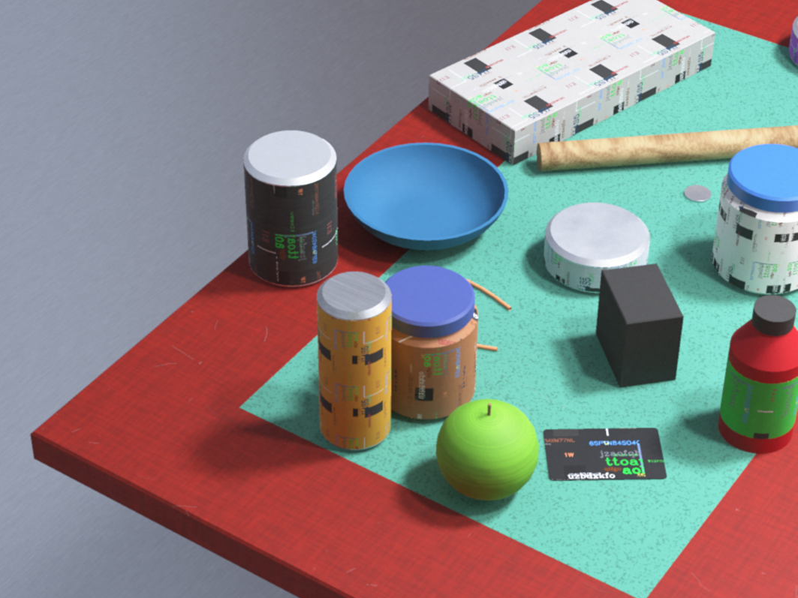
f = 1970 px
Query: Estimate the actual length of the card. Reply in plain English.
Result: The overall length of the card works out to 9cm.
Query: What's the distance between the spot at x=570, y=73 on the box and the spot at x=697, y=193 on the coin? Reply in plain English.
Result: Measured point to point, the spot at x=570, y=73 on the box and the spot at x=697, y=193 on the coin are 17cm apart.
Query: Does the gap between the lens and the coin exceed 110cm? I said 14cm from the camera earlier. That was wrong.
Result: Yep.
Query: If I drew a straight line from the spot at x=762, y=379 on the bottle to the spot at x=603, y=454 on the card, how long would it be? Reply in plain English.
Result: Straight-line distance, the spot at x=762, y=379 on the bottle to the spot at x=603, y=454 on the card: 13cm.
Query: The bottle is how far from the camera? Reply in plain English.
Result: Relative to the camera, the bottle sits at a depth of 140cm.
